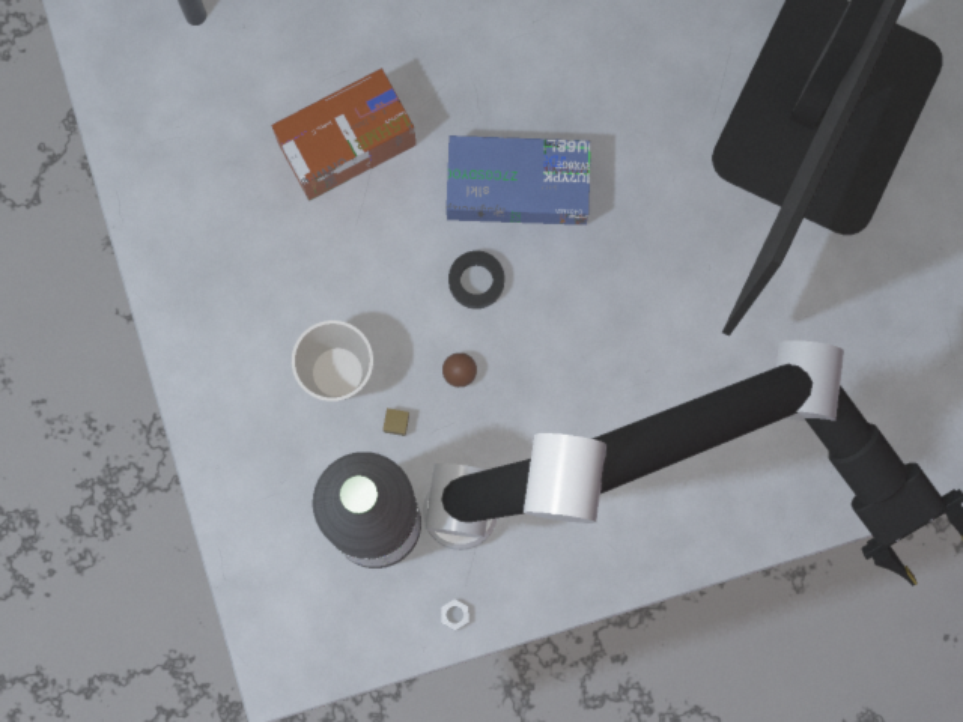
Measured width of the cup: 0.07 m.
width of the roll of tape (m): 0.05
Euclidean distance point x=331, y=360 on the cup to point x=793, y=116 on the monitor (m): 0.47
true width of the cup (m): 0.07
